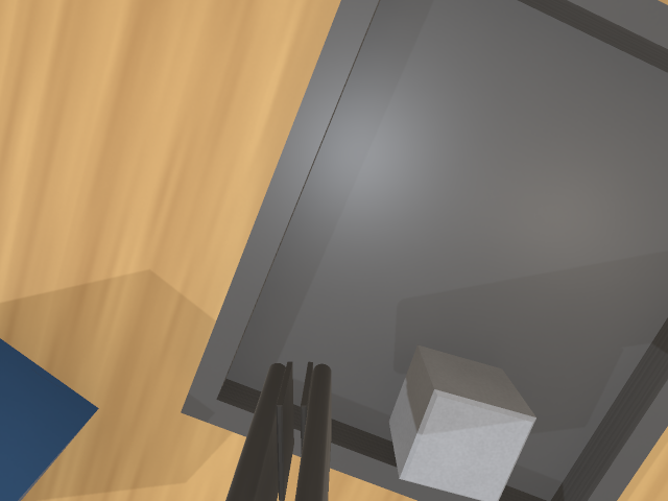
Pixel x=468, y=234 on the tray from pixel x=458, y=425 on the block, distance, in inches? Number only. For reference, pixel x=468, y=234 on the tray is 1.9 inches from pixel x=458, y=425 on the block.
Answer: 1.9
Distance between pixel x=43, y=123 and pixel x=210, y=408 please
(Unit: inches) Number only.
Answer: 3.4
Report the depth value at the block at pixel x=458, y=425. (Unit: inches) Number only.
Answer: 4.3
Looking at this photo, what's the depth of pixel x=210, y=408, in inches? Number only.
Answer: 4.9
